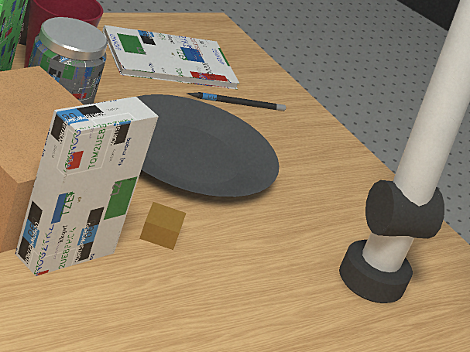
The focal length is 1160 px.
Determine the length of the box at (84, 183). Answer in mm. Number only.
181
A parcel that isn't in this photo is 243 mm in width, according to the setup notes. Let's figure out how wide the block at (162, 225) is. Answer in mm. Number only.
38
